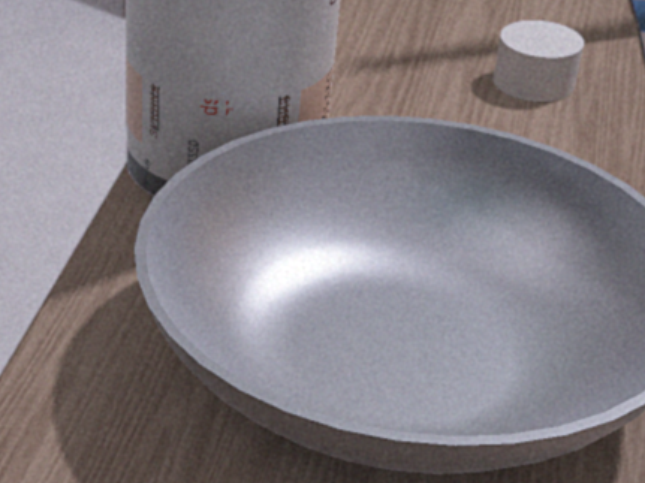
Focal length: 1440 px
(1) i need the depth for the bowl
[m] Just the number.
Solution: 0.423
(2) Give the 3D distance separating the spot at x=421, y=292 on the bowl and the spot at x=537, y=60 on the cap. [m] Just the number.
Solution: 0.138
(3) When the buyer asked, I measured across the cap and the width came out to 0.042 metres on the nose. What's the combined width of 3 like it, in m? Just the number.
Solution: 0.126
